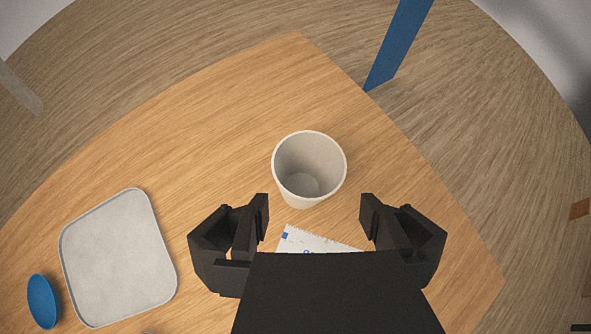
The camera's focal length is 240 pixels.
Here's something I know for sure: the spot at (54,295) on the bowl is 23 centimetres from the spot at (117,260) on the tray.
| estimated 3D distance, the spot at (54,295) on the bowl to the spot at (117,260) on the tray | 23 centimetres |
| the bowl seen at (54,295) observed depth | 31 centimetres |
